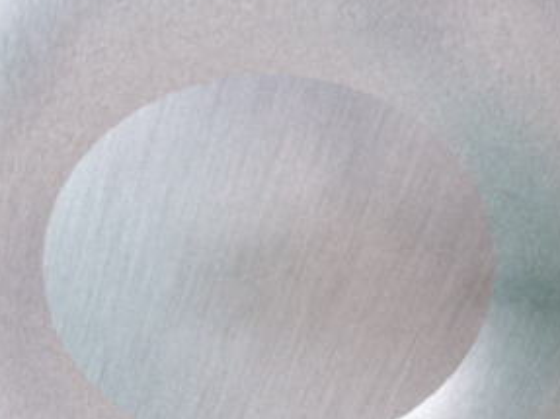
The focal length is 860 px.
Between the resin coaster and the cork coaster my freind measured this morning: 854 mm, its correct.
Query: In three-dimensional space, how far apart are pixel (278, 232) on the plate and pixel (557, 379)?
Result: About 74 mm.
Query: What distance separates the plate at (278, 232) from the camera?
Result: About 196 mm.
